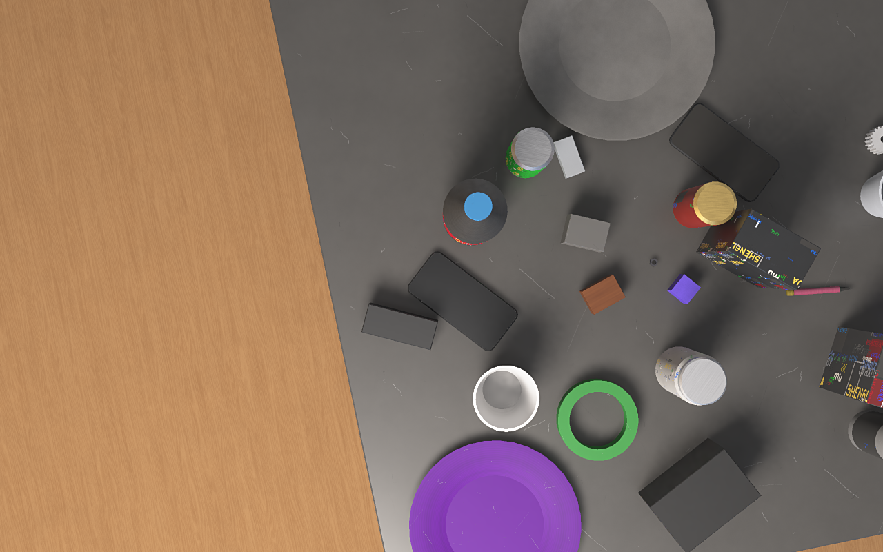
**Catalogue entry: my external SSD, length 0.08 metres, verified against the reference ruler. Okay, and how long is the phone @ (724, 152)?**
0.14 metres.

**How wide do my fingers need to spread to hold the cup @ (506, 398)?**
0.08 metres.

